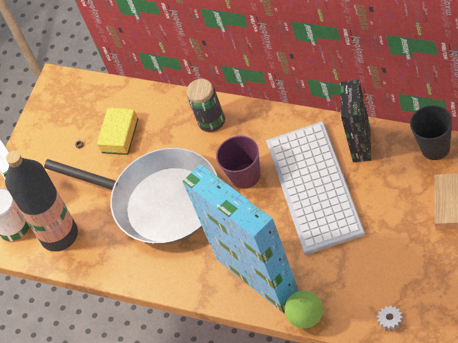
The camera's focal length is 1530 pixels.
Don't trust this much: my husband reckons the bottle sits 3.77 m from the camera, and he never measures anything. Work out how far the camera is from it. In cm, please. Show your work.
True size: about 8.5 cm
Edge pixels: (21, 210), (56, 189)
Size in pixels = sqrt((56 - 21)^2 + (210 - 189)^2) = 41 px
Distance = focal length * true size / size in pixels = 1530 * 8.5 / 41 = 317.2 cm
